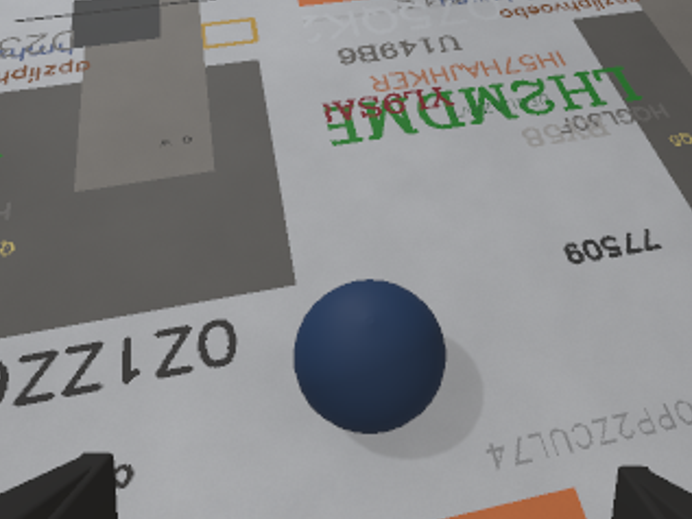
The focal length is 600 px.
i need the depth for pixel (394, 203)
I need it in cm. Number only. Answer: 22.4
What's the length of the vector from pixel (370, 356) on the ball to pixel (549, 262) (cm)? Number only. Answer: 9.3
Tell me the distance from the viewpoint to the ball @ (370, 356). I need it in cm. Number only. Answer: 14.7
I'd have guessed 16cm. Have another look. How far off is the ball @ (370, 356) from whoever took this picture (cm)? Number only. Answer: 14.7
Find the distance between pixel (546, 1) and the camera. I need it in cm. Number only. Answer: 29
